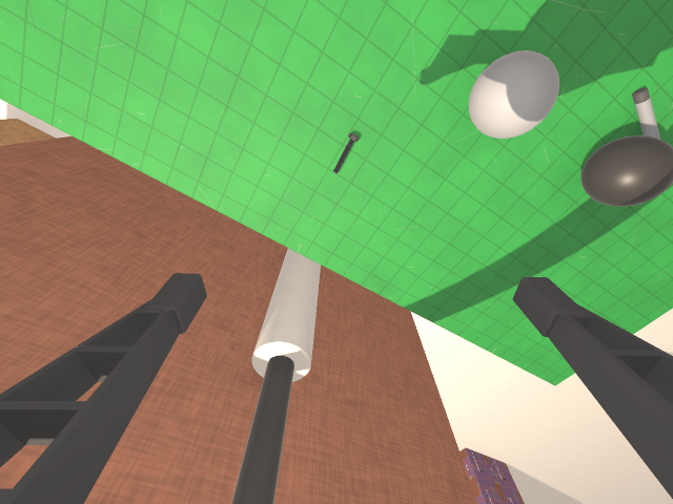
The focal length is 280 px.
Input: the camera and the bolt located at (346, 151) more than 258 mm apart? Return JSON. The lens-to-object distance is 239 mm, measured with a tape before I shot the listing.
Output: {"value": false}
